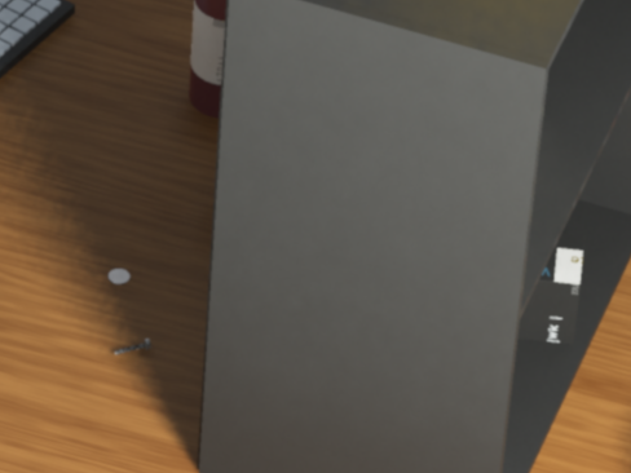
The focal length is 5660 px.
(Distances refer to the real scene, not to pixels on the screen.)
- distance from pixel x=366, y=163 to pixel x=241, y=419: 0.33 m.
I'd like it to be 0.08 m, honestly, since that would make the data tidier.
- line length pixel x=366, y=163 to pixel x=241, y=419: 0.33 m.
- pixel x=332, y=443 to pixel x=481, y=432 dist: 0.14 m.
